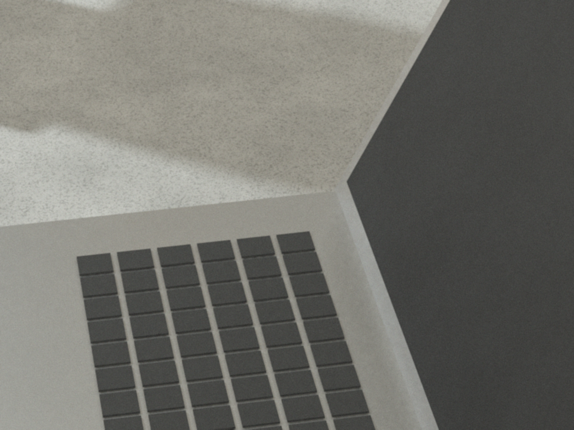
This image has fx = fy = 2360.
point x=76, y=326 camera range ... 1.057 metres
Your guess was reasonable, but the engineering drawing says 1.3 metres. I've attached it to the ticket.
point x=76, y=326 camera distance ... 1.3 metres
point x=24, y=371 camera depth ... 1.263 metres
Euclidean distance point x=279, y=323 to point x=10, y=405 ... 0.159 metres
